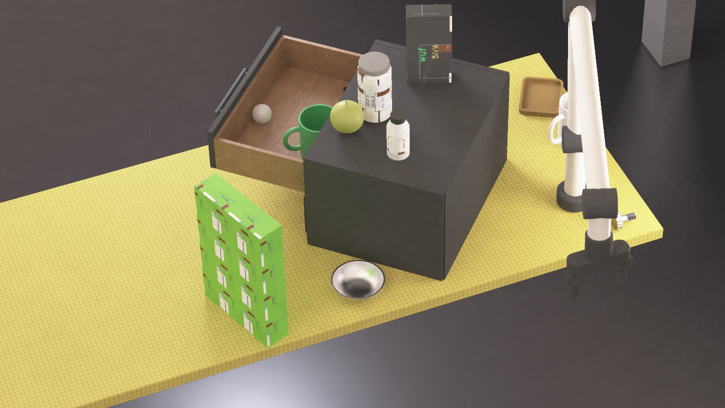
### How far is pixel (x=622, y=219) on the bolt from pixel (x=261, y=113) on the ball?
about 2.5 ft

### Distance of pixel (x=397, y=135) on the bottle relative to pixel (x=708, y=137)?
about 5.6 ft

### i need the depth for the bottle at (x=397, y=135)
about 14.2 ft

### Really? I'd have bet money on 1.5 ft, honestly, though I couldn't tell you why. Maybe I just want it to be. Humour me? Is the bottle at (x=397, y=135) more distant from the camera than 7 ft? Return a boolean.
true

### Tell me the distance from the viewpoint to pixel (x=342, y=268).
about 14.6 ft

